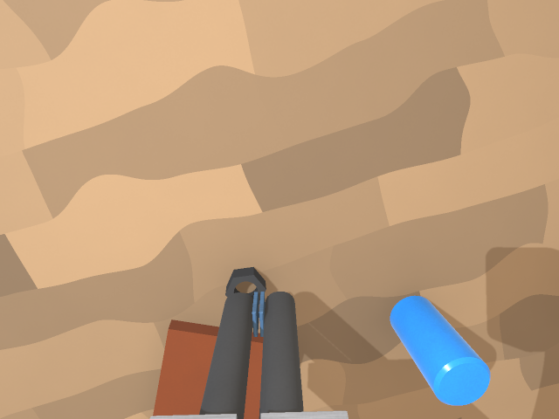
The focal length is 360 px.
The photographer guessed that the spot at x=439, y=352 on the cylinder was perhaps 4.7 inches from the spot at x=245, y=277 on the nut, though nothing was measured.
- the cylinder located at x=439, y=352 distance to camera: 5.6 inches.
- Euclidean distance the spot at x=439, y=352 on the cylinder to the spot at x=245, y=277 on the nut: 3.3 inches.
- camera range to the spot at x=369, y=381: 7.7 inches.
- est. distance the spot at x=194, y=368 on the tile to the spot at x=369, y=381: 3.6 inches.
